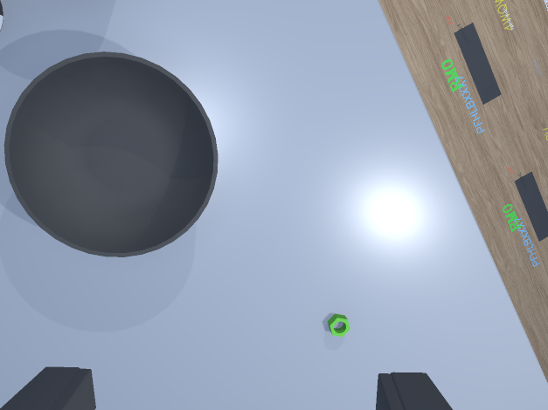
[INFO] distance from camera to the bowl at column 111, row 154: 32.1 cm.
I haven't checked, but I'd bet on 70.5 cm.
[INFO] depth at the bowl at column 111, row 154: 32.1 cm.
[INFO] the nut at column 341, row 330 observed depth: 37.3 cm.
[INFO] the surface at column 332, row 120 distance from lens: 34.1 cm.
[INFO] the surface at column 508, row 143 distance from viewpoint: 102.9 cm.
